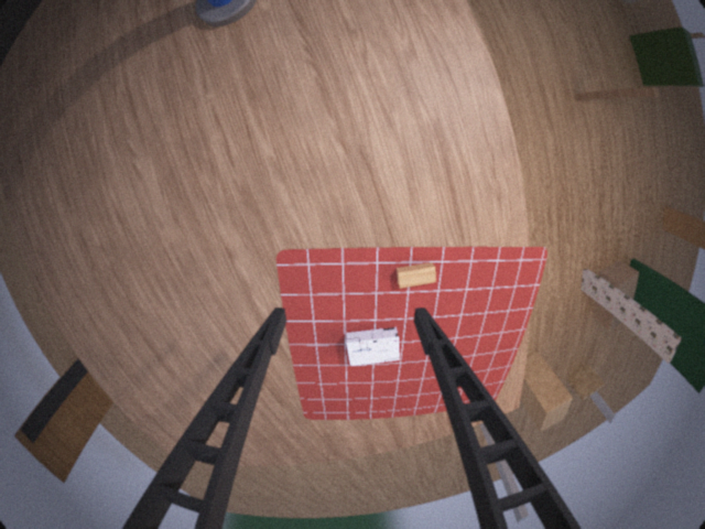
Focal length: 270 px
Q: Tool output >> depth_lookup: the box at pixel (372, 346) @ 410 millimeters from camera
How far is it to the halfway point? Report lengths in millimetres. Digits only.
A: 205
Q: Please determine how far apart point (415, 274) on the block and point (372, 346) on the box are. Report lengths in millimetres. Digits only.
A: 132
